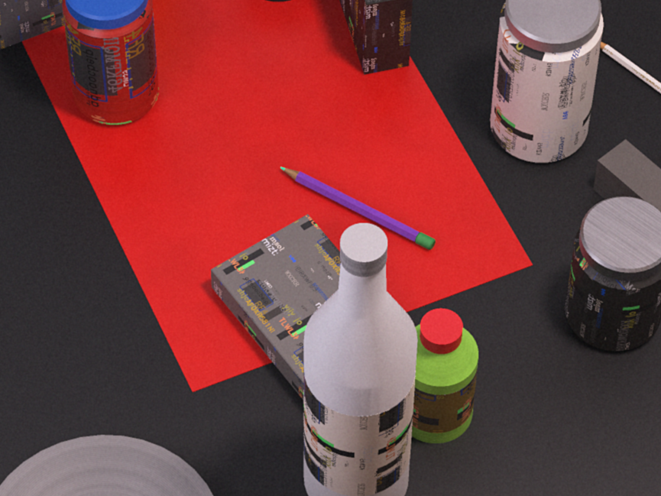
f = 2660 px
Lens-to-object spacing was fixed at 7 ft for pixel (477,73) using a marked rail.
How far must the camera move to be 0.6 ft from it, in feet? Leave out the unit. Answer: 6.4
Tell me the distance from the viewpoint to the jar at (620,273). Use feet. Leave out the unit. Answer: 6.2
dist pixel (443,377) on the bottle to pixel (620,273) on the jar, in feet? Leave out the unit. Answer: 0.5
